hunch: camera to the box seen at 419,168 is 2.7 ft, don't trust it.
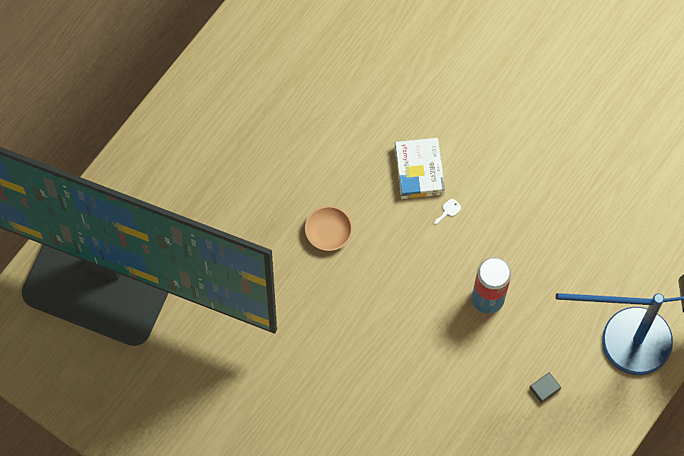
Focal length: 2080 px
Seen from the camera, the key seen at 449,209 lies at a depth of 11.1 ft.
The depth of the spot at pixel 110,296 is 10.9 ft.
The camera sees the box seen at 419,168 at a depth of 11.1 ft.
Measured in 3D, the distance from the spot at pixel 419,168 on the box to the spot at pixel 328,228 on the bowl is 0.6 ft.
